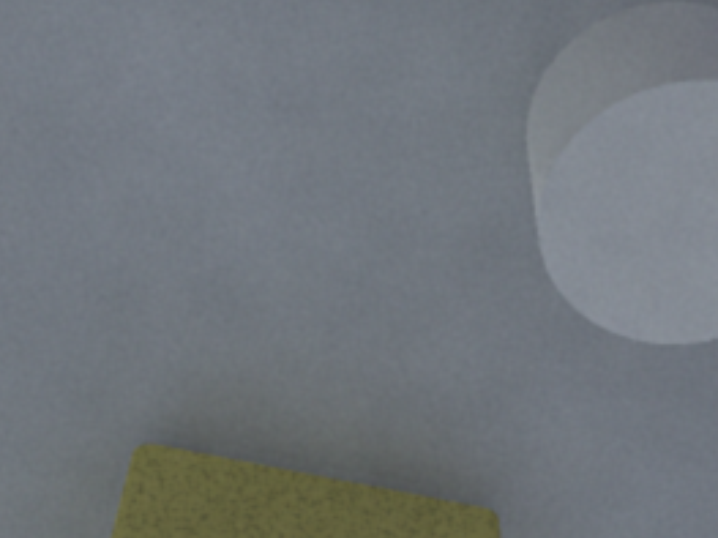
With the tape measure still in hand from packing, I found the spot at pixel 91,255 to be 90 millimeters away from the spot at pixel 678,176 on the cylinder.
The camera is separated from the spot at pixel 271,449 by 246 millimeters.
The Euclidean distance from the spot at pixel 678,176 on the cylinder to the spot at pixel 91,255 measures 90 millimeters.
